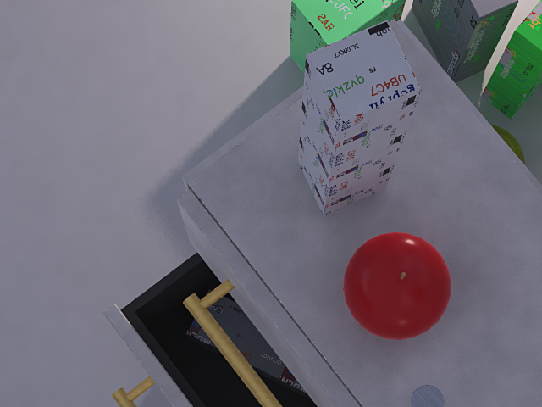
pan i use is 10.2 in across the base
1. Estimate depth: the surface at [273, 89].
52.7 in
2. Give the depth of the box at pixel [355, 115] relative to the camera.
24.7 in
